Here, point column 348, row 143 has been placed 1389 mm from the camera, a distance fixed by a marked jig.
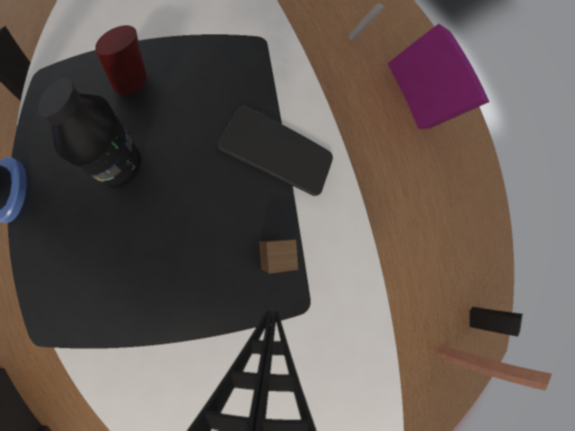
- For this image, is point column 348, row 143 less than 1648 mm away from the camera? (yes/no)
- Yes.
